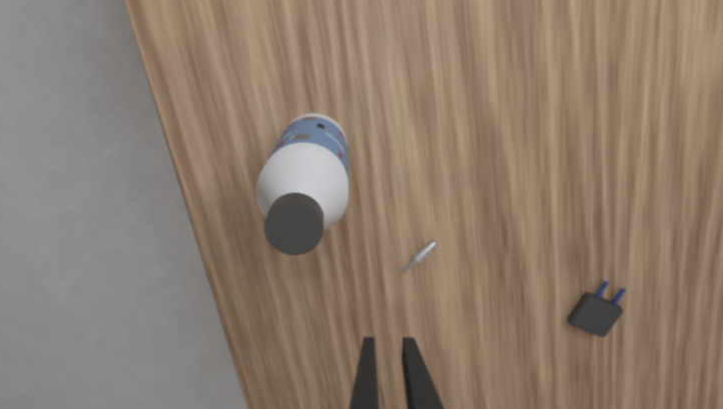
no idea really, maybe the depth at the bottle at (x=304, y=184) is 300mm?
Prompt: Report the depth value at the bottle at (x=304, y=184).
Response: Measured from the camera, the bottle at (x=304, y=184) is 264mm away.

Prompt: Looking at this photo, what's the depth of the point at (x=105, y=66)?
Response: The point at (x=105, y=66) sits 1045mm from the camera.

